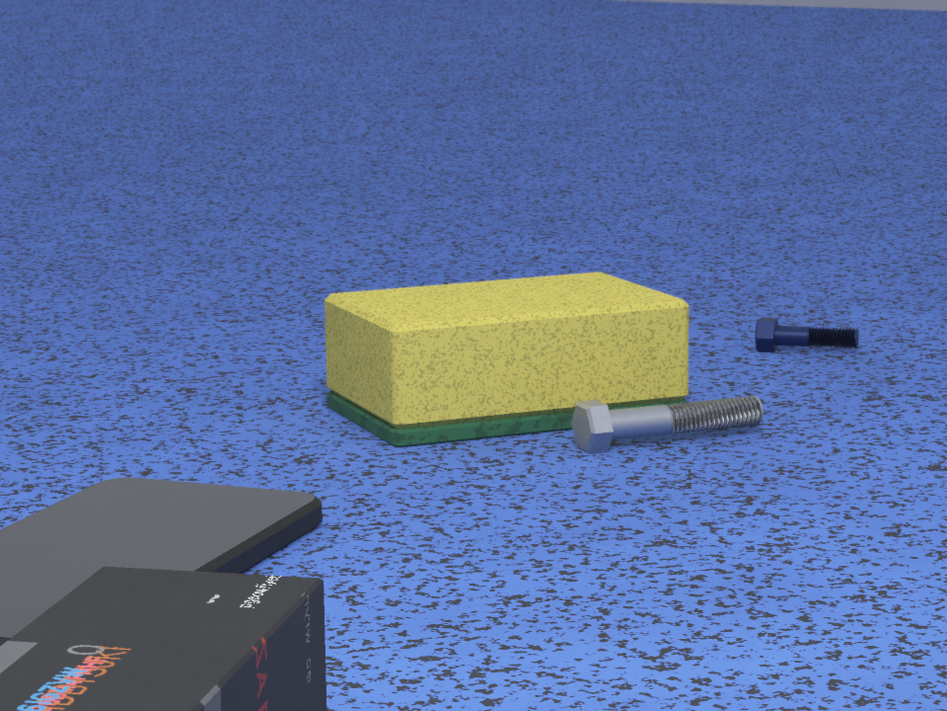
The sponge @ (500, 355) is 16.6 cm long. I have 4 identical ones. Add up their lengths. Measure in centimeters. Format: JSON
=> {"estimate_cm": 66.4}
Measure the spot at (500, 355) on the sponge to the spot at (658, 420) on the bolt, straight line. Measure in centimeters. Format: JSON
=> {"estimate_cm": 7.5}
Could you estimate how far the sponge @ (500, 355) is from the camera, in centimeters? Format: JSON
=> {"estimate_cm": 104.7}
